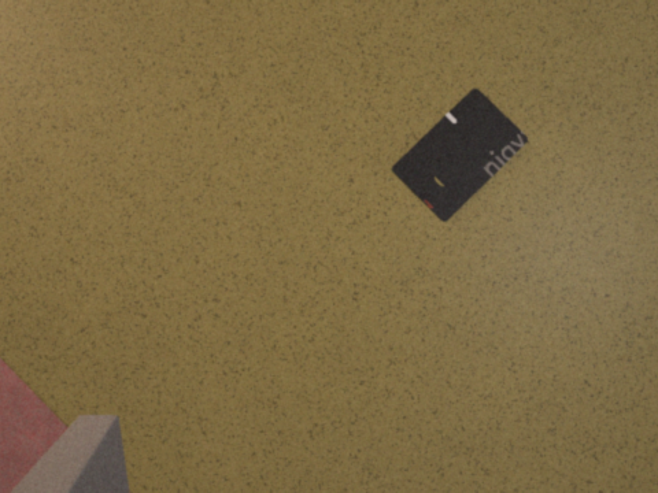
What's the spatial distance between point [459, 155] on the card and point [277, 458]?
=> about 240mm
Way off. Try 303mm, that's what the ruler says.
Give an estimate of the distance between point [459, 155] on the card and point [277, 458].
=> 303mm
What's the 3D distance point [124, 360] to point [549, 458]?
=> about 367mm
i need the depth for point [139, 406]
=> about 496mm
